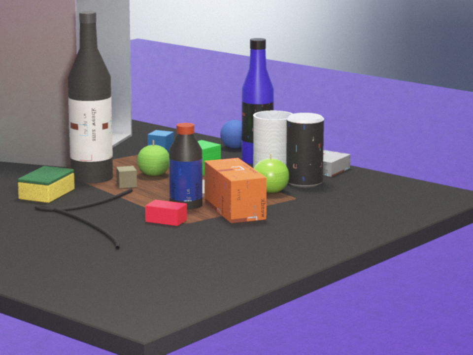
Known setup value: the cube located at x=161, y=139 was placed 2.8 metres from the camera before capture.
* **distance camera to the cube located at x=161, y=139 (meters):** 2.8
